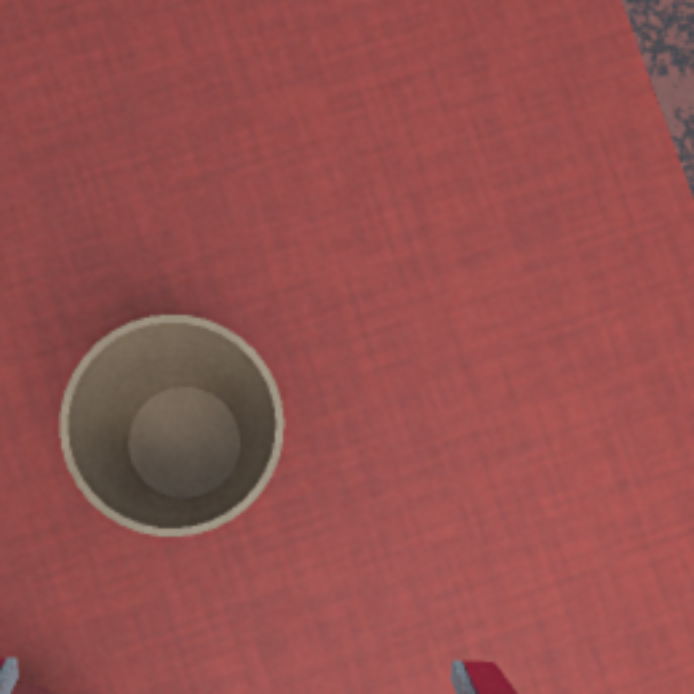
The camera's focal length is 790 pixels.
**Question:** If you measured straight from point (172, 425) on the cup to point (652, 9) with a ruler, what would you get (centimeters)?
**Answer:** 106

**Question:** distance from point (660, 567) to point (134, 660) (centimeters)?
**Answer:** 26

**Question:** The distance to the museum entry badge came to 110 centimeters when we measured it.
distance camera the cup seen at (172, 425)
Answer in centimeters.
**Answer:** 37

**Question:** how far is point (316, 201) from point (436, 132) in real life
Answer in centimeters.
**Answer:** 7

